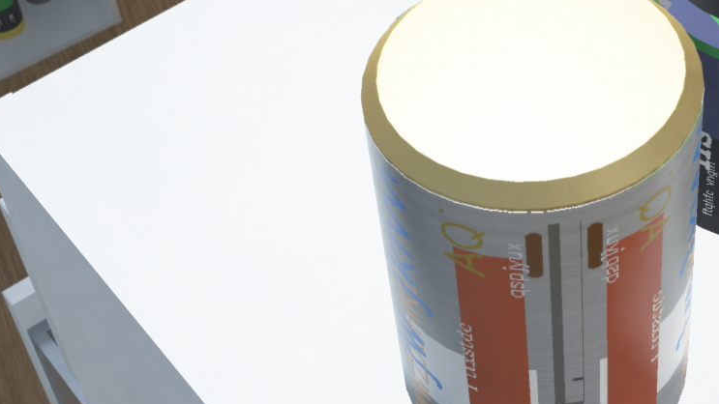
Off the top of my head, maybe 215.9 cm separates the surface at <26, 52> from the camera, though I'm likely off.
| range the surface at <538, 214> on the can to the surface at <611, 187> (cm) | 1.6 |
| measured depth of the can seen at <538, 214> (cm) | 33.4 |
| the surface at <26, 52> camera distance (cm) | 252.7 |
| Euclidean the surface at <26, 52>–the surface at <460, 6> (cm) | 222.9 |
